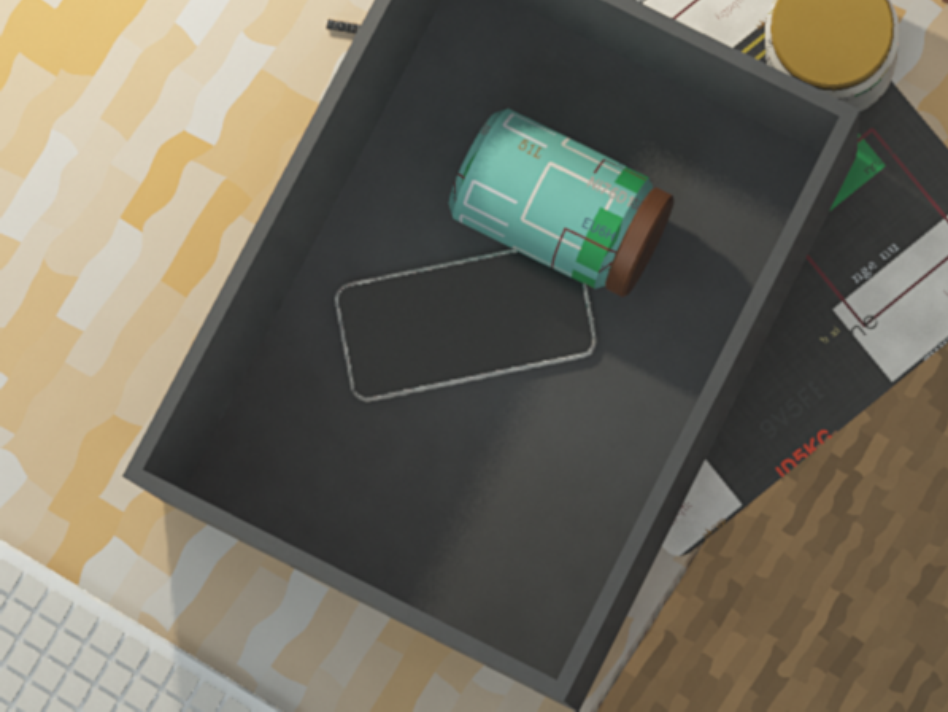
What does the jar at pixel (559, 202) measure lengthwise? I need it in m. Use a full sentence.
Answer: The true length of the jar at pixel (559, 202), not its pixel size, is 0.13 m.
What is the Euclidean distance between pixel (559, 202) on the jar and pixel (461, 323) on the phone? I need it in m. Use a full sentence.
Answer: The direct distance between pixel (559, 202) on the jar and pixel (461, 323) on the phone works out to 0.12 m.
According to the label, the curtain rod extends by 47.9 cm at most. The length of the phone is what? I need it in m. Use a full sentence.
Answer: Along its longest axis, the phone measures 0.16 m.
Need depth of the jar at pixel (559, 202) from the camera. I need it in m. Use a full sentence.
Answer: The scene depth at the jar at pixel (559, 202) is 2.71 m.
